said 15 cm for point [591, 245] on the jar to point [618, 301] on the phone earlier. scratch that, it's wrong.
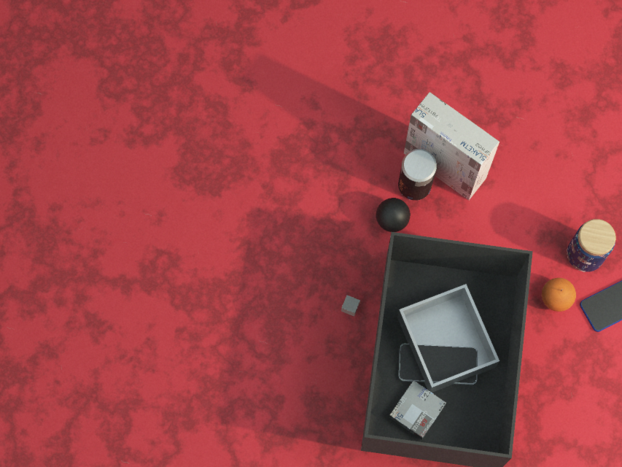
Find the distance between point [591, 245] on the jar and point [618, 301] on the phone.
I'd say 16 cm.
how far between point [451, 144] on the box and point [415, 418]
roughly 51 cm
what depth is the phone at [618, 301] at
Roughly 276 cm from the viewpoint.
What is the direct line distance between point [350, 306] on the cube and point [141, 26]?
They're about 73 cm apart.
